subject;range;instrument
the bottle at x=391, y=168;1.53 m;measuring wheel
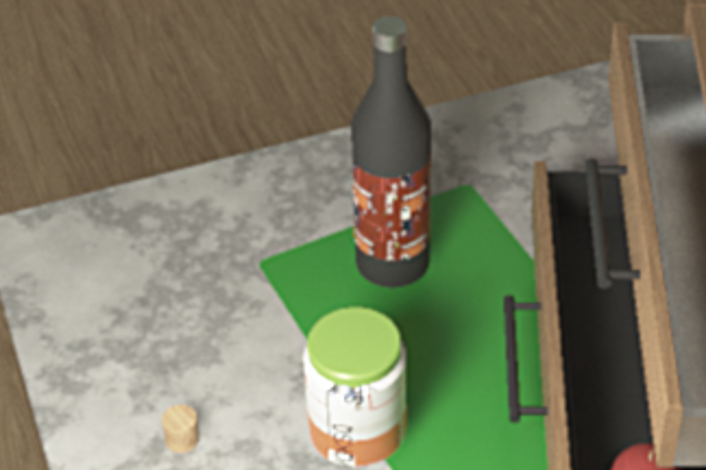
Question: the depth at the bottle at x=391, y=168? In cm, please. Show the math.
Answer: Depth ~ 153.0 cm (as stated)
So the depth is 153.0 cm.
